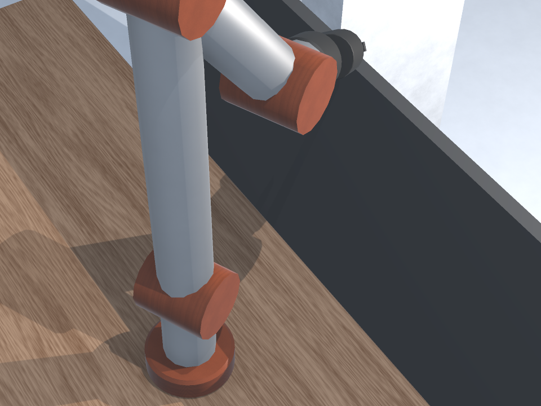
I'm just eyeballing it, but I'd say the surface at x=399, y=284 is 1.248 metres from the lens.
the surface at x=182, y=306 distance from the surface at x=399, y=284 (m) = 0.447
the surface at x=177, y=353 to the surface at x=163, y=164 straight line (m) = 0.325
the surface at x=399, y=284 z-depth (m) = 1.565
